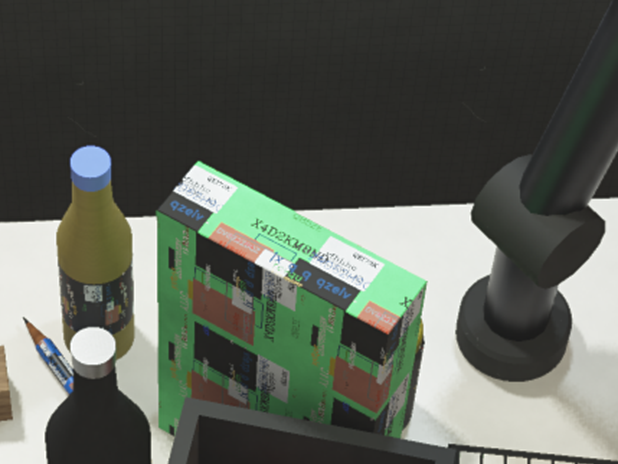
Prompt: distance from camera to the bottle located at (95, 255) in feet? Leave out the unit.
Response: 5.5

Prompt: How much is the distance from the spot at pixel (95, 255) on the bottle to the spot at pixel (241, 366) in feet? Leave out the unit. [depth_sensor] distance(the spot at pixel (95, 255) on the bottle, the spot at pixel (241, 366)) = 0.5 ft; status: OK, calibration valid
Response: 0.5

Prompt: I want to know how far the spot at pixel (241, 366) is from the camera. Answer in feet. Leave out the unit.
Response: 5.2

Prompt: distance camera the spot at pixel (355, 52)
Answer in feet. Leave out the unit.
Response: 6.4

